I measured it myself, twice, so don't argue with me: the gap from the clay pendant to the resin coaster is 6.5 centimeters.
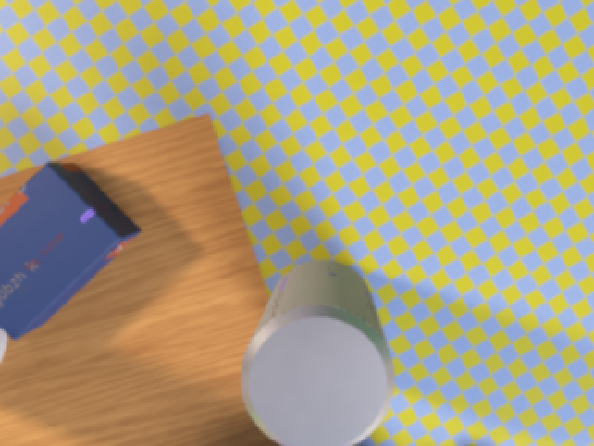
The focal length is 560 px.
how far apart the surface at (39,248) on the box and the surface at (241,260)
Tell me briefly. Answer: Around 11.3 centimeters, point to point.
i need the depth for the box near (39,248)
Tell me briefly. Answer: Somewhere near 32.3 centimeters.
